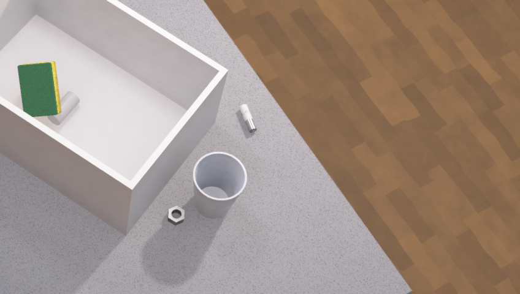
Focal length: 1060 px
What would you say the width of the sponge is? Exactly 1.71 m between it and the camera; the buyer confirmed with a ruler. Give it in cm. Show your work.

Depth ≈ 171.0 cm (given)
Edge pixels: (21, 91), (57, 87)
Size in the image = √((57 − 21)² + (91 − 87)²) = 36 px
Physical size = depth × size in the image ÷ focal length = 171.0 × 36 ÷ 1060 = 5.8 cm
